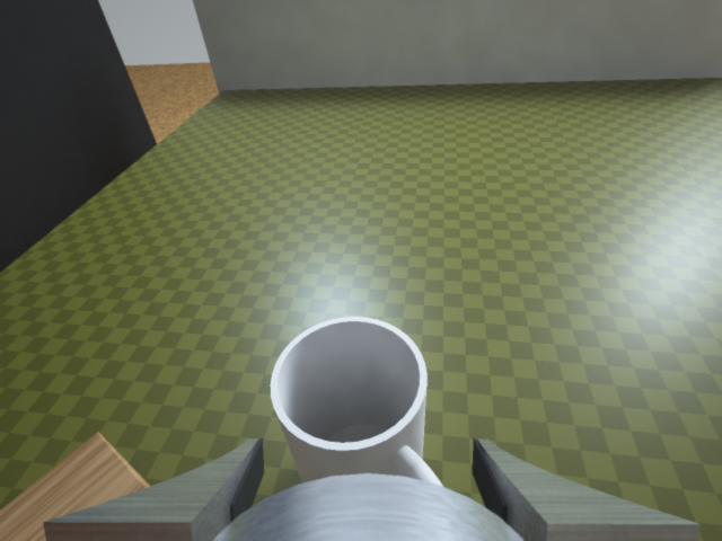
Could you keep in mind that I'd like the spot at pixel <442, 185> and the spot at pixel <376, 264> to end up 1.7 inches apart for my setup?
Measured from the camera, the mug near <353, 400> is 10 inches away.
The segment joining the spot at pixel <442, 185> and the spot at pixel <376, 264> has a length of 6.6 inches.
